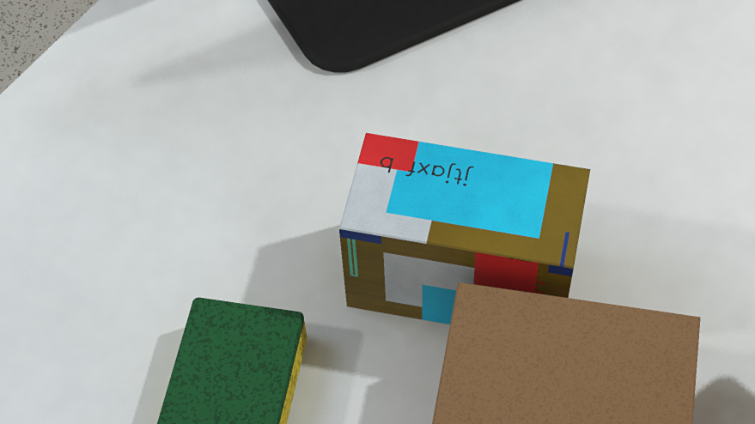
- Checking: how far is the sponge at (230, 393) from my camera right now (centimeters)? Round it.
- ~70 centimetres
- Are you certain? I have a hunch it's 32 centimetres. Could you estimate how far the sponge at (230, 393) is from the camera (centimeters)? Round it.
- ~70 centimetres
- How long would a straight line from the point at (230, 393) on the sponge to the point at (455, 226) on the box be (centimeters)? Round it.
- ~15 centimetres
